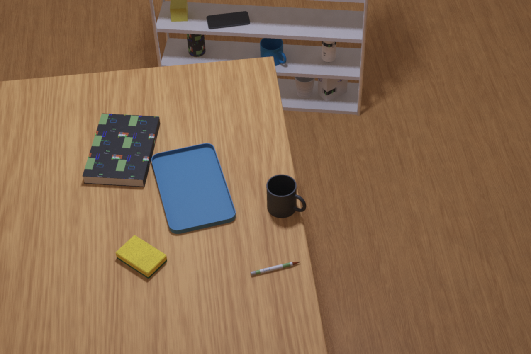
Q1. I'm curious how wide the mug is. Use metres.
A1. 0.09 metres.

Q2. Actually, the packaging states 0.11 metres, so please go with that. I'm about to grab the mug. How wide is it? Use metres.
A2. 0.11 metres.

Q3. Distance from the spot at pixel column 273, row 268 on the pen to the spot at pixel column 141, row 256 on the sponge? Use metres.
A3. 0.43 metres.

